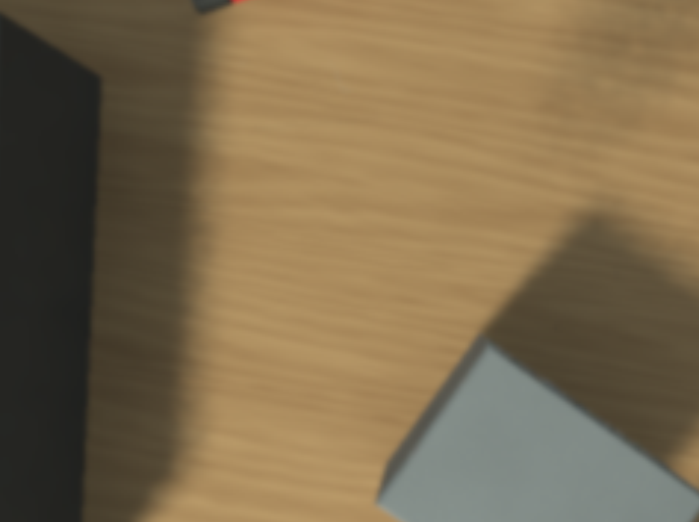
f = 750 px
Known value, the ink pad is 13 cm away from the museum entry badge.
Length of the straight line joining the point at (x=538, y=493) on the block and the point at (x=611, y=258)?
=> Around 7.6 cm.
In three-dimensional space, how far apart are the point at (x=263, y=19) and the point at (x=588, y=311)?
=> Around 12.3 cm.
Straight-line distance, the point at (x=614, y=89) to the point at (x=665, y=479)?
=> Around 10.9 cm.
